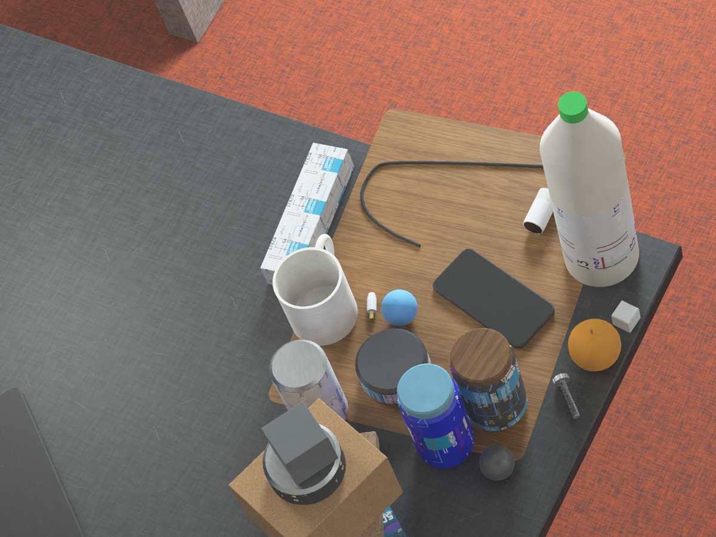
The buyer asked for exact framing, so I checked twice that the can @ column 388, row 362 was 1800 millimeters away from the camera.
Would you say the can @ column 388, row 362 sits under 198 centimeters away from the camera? yes
